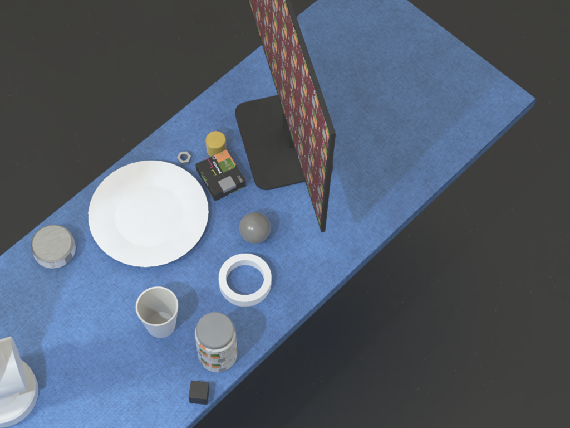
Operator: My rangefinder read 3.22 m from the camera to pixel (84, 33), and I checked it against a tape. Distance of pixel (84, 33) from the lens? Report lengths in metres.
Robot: That's given as 3.22 m.
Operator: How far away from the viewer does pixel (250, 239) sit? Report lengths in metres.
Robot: Depth: 2.19 m.
